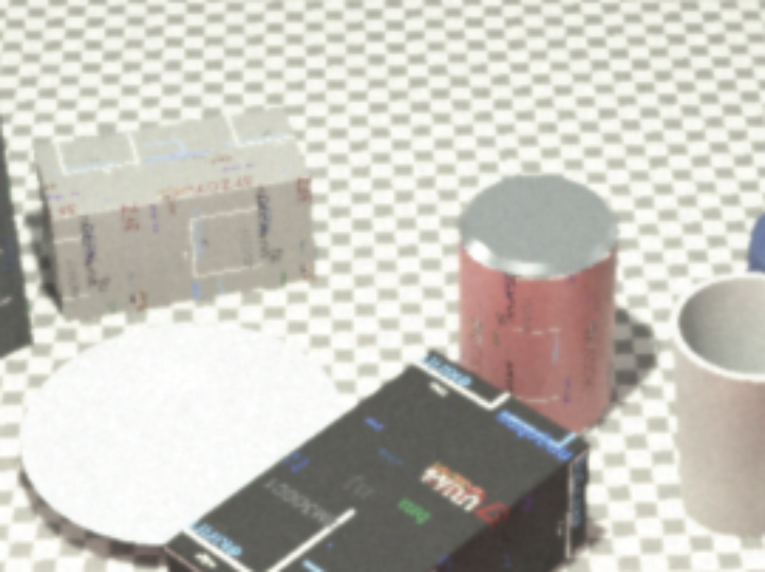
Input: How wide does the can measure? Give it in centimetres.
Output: About 7.3 centimetres
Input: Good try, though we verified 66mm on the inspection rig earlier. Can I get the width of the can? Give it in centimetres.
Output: 6.6 centimetres
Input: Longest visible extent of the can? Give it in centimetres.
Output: About 9.6 centimetres
